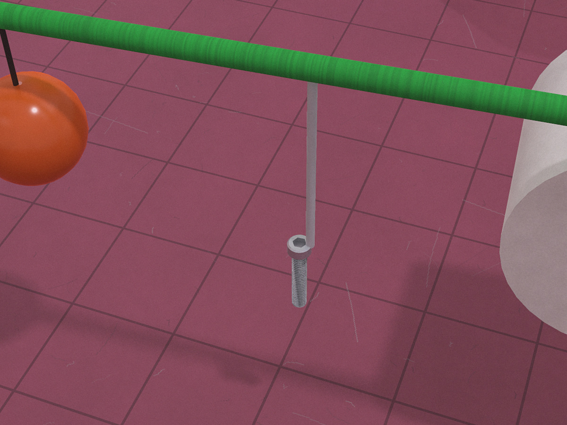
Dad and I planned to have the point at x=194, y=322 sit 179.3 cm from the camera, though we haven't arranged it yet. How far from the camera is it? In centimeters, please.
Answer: 47.9 cm
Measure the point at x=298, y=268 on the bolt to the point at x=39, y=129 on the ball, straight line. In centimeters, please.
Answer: 10.9 cm
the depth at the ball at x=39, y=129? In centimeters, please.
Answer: 35.4 cm
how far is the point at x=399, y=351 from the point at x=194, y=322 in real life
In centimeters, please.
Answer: 9.9 cm
